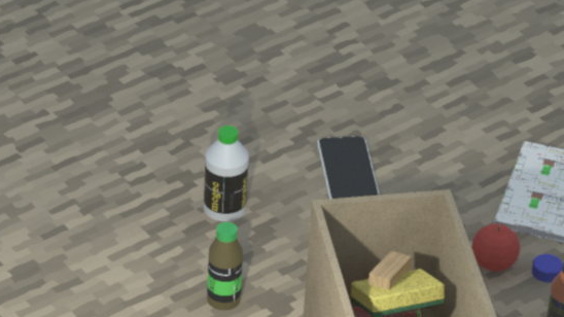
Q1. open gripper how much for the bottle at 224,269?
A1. 0.05m.

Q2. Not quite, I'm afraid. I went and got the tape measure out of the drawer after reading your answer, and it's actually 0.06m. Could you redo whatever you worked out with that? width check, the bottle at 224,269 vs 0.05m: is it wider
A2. Yes.

